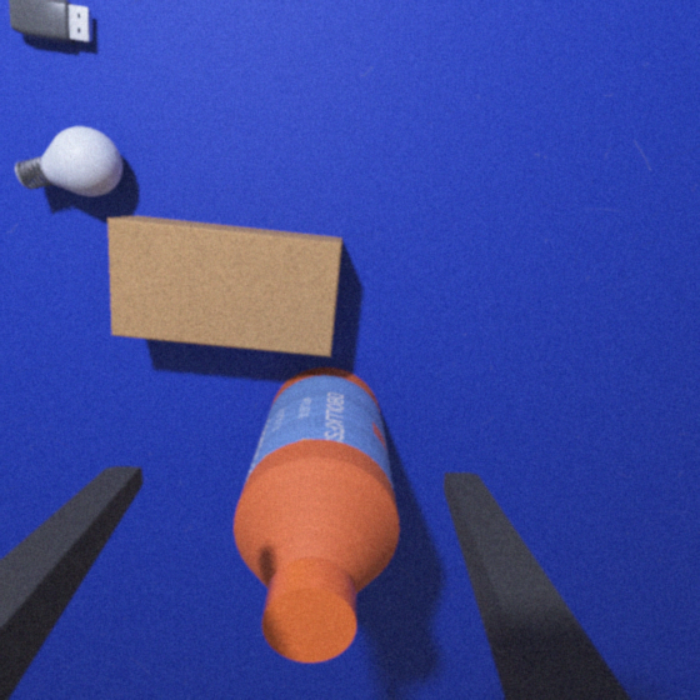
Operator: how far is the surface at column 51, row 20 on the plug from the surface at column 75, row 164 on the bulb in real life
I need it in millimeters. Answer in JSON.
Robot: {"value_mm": 69}
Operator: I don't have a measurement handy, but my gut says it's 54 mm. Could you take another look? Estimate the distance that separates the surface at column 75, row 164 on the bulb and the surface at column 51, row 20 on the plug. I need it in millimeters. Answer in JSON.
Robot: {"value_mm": 69}
